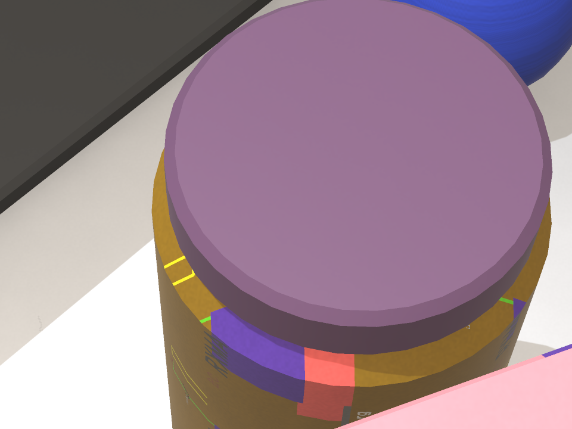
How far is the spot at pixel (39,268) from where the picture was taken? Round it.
43 cm.

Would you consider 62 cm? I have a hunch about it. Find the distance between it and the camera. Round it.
43 cm.

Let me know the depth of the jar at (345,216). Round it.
27 cm.

